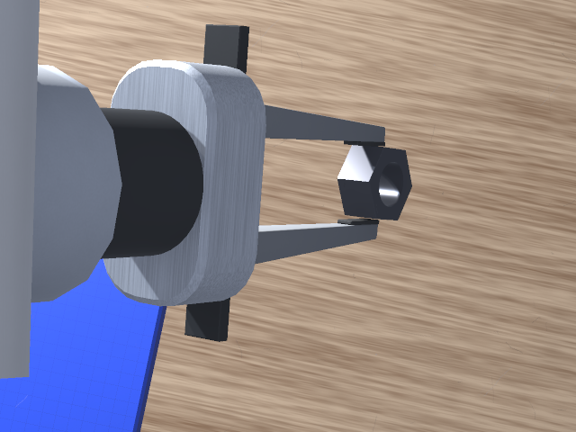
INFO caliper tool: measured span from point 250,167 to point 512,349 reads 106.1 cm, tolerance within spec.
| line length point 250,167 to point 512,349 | 106.1 cm |
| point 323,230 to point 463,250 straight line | 96.5 cm |
